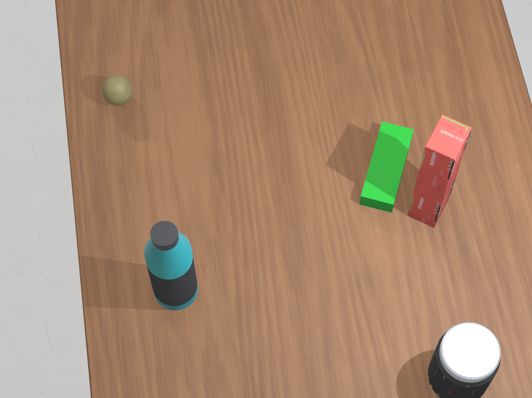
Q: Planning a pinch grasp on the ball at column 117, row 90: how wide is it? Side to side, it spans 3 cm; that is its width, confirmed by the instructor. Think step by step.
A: Real size = 3.0 cm (as stated)
No estimate is needed, so the answer is 3.0 cm.
